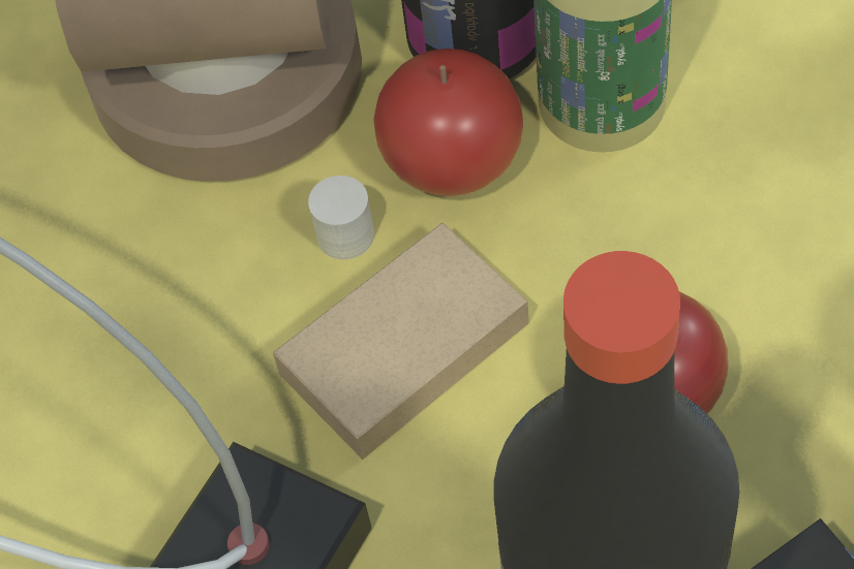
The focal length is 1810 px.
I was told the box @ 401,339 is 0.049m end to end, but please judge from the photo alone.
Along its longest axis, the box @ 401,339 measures 0.098m.
